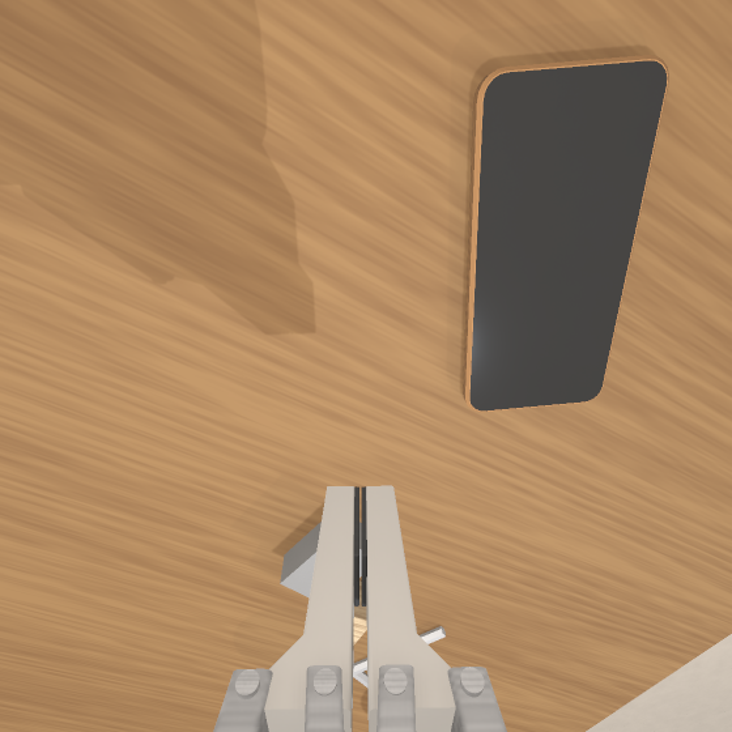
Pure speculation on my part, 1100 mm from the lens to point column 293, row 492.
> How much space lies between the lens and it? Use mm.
Point column 293, row 492 is at a depth of 247 mm.
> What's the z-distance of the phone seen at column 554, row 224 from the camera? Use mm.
The depth of the phone seen at column 554, row 224 is 176 mm.
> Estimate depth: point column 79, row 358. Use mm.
Point column 79, row 358 is at a depth of 202 mm.
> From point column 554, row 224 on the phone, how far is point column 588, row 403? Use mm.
The straight-line distance between point column 554, row 224 on the phone and point column 588, row 403 is 106 mm.
